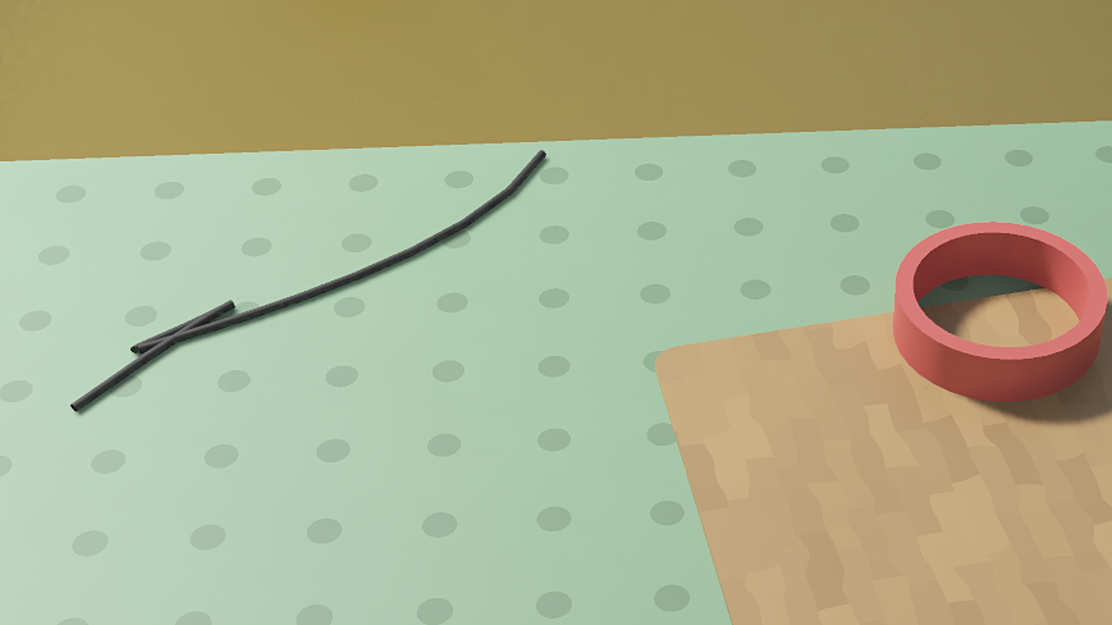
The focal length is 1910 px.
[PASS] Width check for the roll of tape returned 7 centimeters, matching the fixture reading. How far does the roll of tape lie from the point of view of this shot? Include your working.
Actual size = 7.0 cm (given)
Edge pixels: (895, 303), (1103, 320)
Size in pixels = √((1103 - 895)² + (320 - 303)²) = 209 px
Depth = focal length × actual size / size in pixels = 1910 × 7.0 / 209 = 64.0 cm
